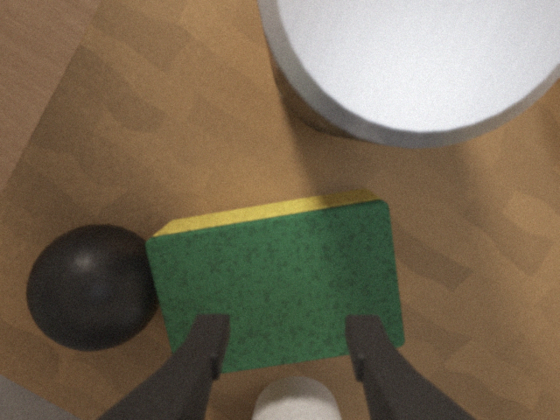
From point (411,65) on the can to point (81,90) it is 16.6 centimeters.
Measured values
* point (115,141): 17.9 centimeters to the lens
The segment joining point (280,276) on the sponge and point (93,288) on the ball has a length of 6.8 centimeters.
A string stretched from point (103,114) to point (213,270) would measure 8.7 centimeters.
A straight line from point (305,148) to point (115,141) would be 8.6 centimeters long.
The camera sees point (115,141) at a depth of 17.9 centimeters.
